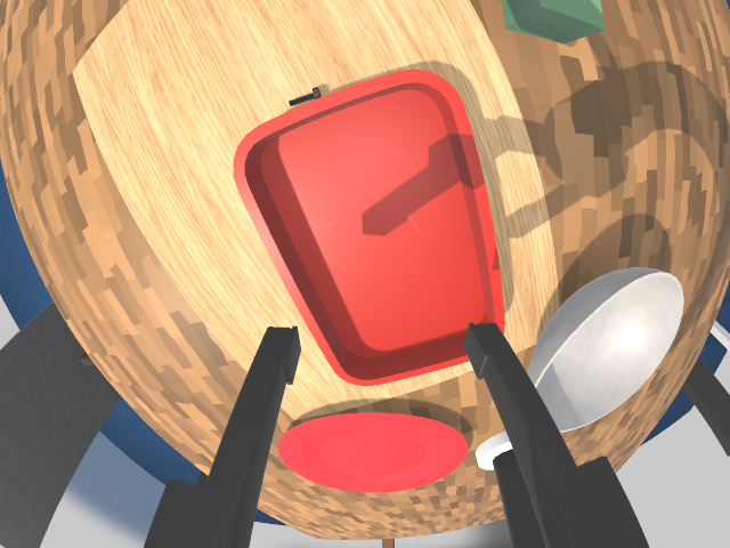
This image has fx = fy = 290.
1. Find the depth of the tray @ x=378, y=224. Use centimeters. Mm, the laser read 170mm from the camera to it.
17 cm
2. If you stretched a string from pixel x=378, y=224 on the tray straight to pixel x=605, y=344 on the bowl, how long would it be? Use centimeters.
25.3 cm
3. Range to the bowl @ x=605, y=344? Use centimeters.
21 cm
